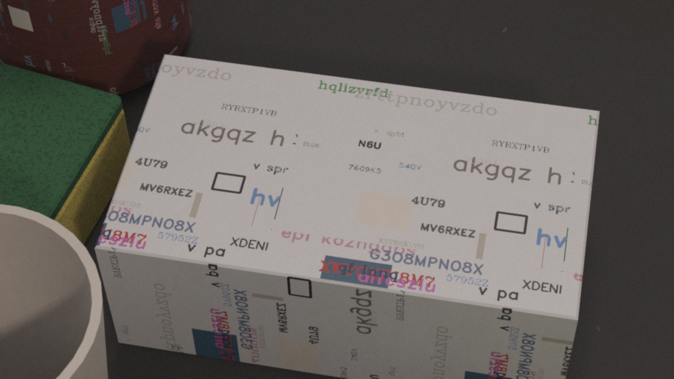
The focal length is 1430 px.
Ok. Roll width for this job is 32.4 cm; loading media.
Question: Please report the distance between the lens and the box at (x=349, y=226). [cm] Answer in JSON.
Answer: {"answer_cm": 48.7}

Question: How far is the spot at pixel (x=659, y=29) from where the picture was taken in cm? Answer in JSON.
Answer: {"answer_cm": 62.7}

